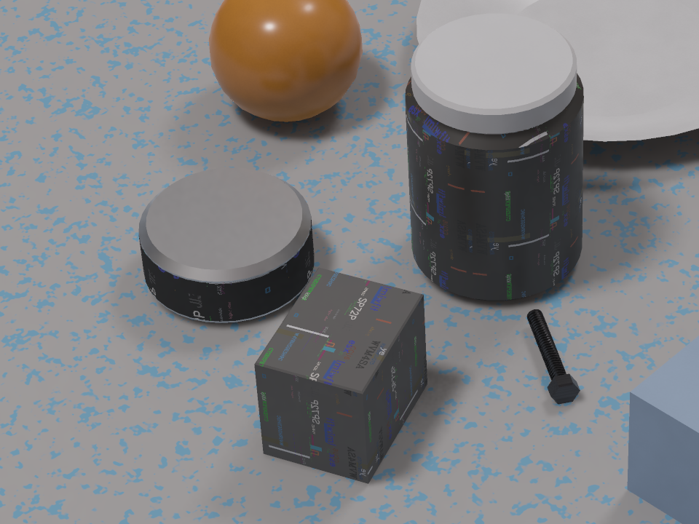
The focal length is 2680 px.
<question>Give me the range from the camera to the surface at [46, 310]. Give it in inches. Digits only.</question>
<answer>52</answer>
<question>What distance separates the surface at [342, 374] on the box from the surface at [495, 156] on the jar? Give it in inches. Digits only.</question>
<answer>5.2</answer>
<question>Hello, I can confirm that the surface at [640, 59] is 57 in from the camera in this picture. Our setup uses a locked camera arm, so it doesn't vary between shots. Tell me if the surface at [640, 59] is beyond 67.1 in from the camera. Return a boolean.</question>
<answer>false</answer>
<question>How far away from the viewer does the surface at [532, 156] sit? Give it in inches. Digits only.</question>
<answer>49.2</answer>
